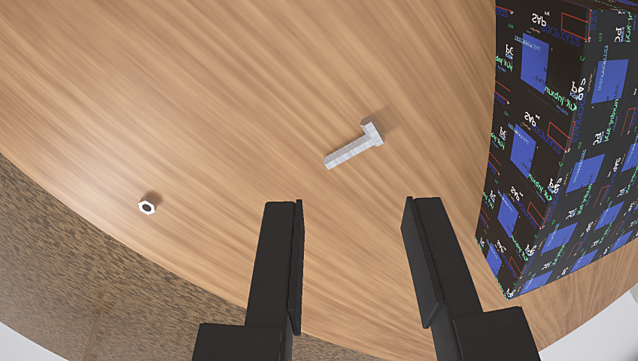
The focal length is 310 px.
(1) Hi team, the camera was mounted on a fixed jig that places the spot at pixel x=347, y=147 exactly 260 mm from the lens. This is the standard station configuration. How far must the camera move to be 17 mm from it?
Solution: It works out to 243 mm.
